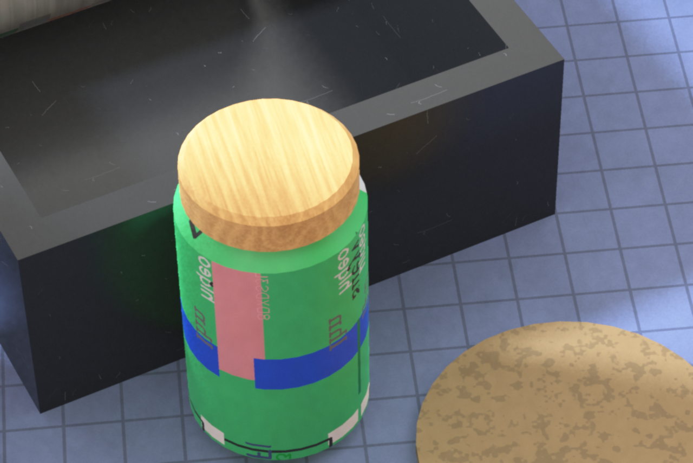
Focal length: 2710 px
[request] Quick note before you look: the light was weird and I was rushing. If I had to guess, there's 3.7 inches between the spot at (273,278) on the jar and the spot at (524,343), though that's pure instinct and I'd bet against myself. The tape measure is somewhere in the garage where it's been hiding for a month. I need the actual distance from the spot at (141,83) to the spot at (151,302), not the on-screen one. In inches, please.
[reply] About 5.6 inches, straight-line.
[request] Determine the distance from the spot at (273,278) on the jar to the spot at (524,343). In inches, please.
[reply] 5.2 inches
